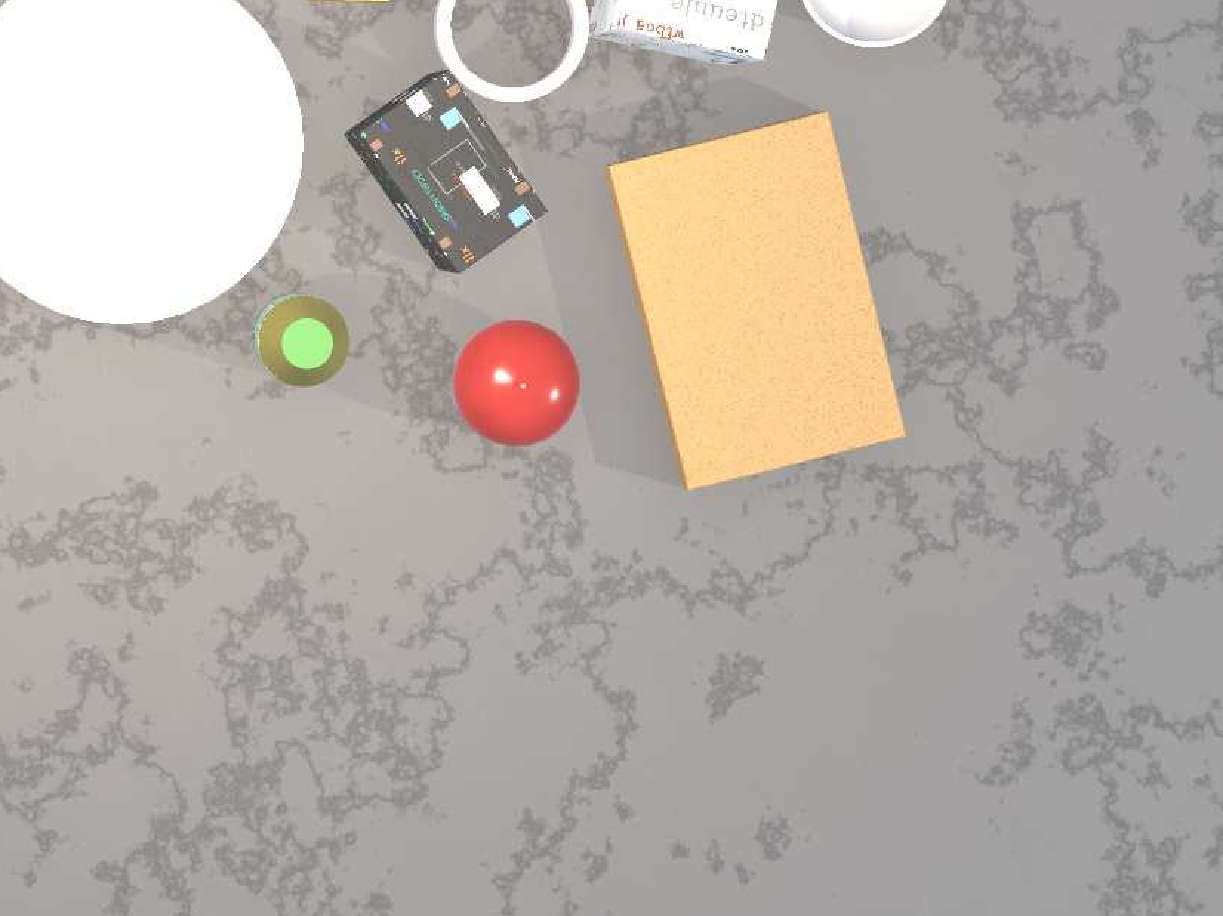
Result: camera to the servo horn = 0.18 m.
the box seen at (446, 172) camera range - 3.21 m
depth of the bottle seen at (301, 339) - 3.24 m
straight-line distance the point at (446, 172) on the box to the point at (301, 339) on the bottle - 0.13 m
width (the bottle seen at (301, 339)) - 0.06 m
